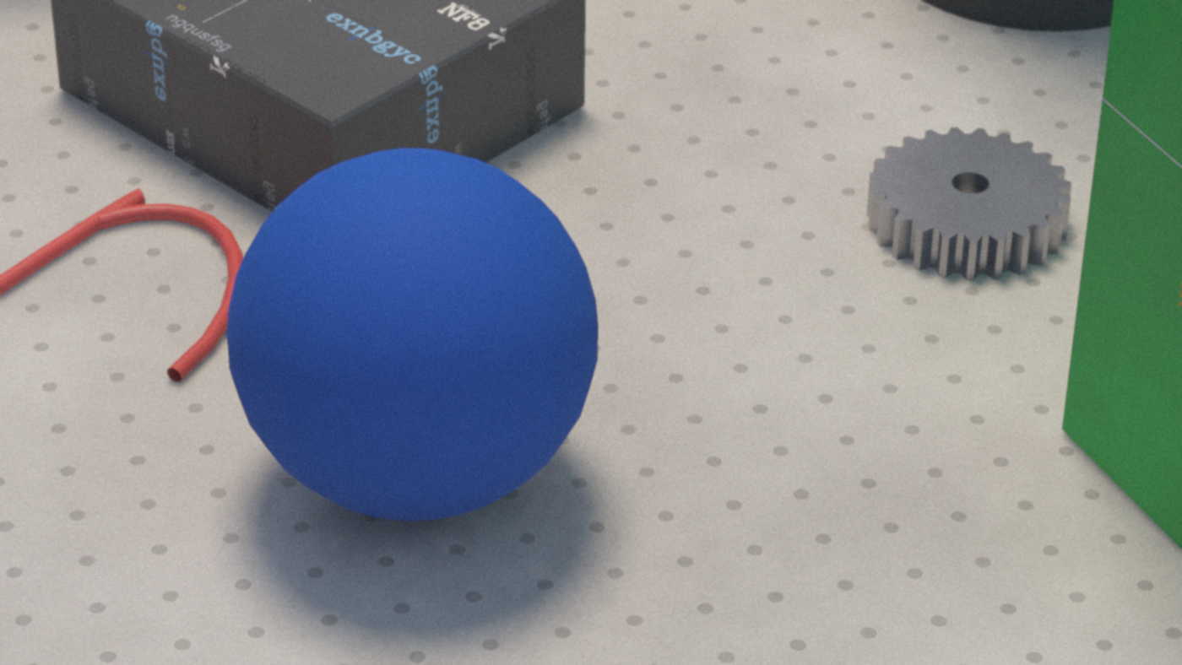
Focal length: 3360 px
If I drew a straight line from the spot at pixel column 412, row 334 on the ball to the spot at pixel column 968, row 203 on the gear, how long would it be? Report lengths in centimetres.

15.5

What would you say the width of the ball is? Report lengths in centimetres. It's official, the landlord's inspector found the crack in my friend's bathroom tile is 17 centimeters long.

6.5

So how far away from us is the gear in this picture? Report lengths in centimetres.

68

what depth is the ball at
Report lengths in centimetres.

57.1

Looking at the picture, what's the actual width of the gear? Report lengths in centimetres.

4

